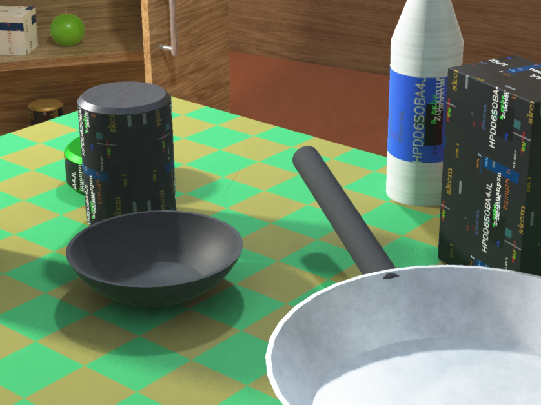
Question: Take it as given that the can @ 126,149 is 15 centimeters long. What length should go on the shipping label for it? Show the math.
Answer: Physical span: about 15.0 cm (given)
So the length is 15.0 cm.
